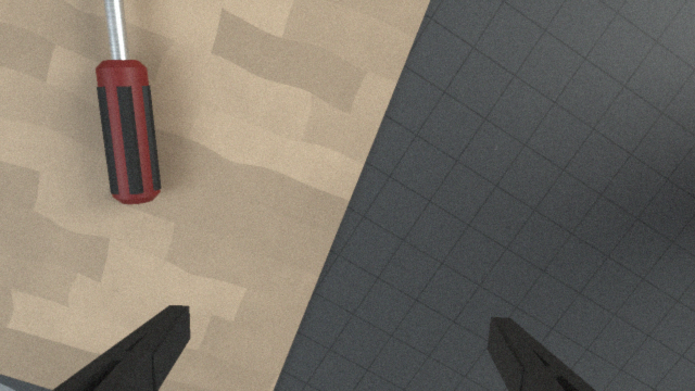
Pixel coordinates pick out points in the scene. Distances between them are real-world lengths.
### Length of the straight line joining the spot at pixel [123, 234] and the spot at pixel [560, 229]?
20.3 cm.

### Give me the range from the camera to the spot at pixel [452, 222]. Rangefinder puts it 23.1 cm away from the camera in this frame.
23.1 cm.

